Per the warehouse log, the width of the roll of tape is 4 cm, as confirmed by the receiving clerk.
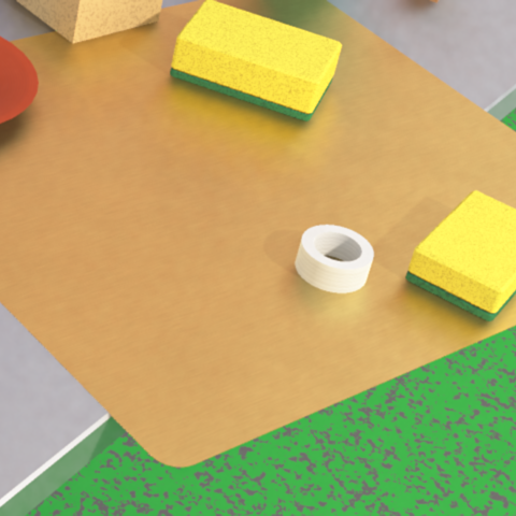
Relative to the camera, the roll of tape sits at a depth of 90.3 cm.
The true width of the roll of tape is 4 cm.
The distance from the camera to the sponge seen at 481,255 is 92.6 cm.
